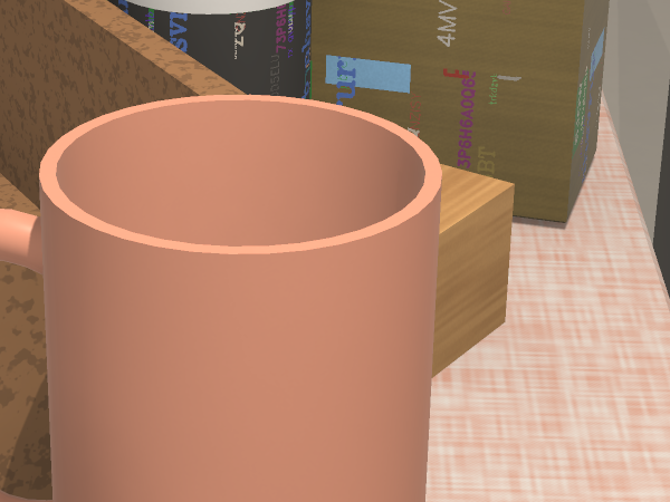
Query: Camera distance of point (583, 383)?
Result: 0.523 m
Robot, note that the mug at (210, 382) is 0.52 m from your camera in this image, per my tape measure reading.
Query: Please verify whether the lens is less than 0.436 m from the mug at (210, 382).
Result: no
